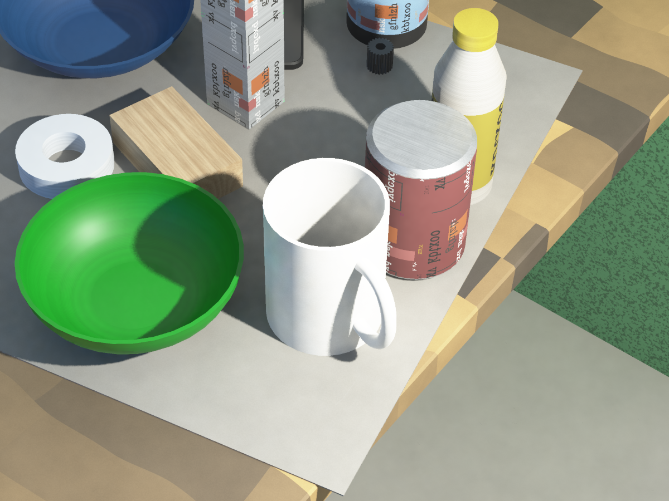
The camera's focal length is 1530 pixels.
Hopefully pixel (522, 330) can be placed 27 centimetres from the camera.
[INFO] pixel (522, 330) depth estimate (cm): 197
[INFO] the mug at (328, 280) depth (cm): 97.3
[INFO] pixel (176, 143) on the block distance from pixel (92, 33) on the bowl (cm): 17.2
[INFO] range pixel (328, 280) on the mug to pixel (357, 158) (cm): 20.4
